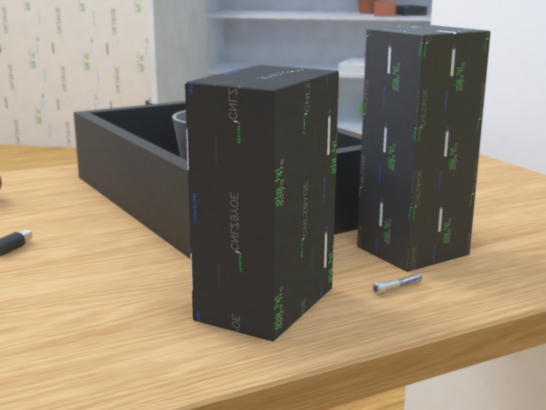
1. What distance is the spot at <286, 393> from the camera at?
427 millimetres.
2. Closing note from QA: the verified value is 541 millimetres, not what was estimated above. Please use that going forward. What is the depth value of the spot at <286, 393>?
541 millimetres.
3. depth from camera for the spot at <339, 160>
802 millimetres.
